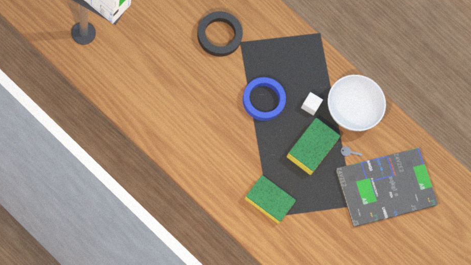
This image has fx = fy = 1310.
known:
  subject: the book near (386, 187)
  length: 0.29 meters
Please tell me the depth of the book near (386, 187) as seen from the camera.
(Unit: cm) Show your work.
Real span = 29.0 cm (given)
Opposite edges: (344, 197), (428, 176)
Apparent span = √((428 − 344)² + (197 − 176)²) = 87 px
Depth = focal length × real span ÷ apparent span = 1310 × 29.0 ÷ 87 = 436.7 cm
